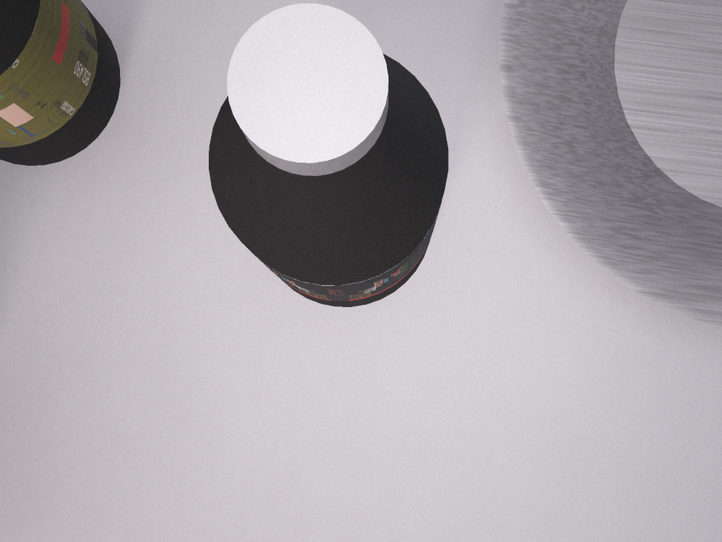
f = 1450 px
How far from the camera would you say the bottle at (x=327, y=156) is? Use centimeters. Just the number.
26.8
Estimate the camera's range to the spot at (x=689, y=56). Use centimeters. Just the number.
49.7
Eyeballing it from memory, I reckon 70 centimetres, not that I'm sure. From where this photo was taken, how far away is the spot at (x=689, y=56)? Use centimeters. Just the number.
49.7
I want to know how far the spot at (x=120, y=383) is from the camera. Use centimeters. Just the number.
49.7
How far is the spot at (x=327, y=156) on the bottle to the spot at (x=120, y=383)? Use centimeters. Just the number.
24.8
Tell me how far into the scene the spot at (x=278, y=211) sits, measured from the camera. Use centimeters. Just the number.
33.1
